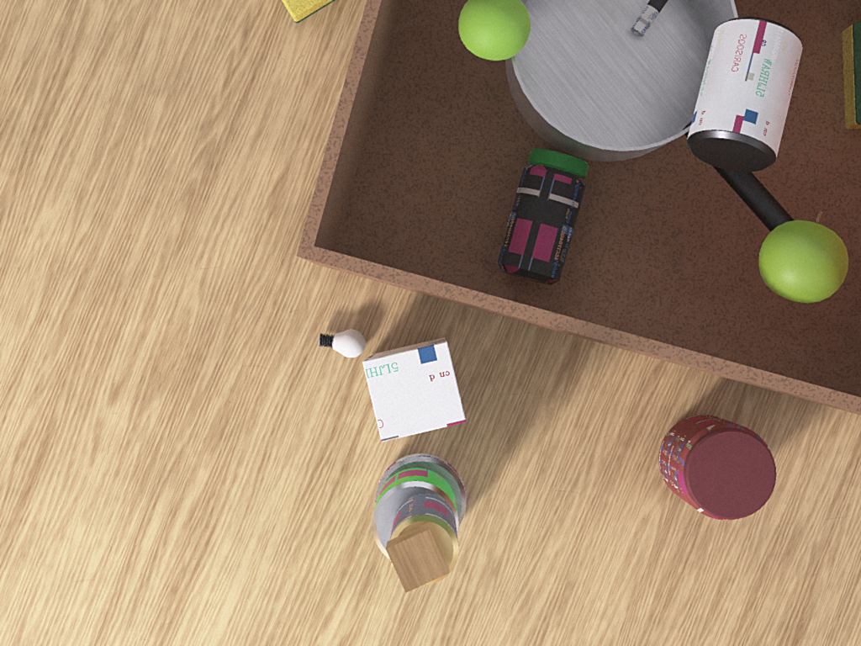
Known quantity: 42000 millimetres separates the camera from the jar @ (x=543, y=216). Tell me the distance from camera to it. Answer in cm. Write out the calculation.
42000 millimetres can't be right, so I'll go by the picture.
True span ≈ 5.8 cm
Opposite edges: (513, 207), (574, 224)
Apparent span = sqrt((574 - 513)^2 + (224 - 207)^2) = 63 px
Focal length ≈ 1420 px
Distance = focal length * true span / apparent span = 1420 * 5.8 / 63 = 130.7 cm
